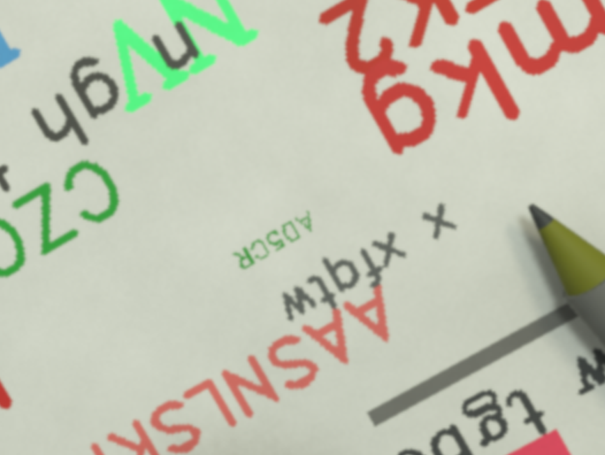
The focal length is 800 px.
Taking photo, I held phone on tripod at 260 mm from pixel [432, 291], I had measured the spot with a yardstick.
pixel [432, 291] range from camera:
260 mm
